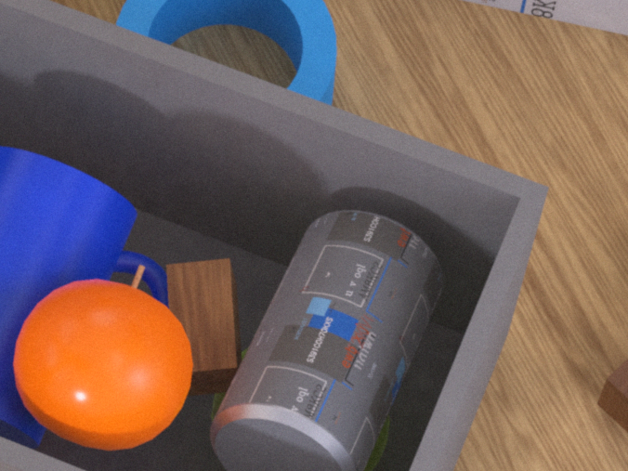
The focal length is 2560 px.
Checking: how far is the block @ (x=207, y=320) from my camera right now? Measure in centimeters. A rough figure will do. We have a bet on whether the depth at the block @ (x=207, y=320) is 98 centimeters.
110 centimeters
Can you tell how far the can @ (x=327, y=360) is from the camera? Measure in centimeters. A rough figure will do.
107 centimeters
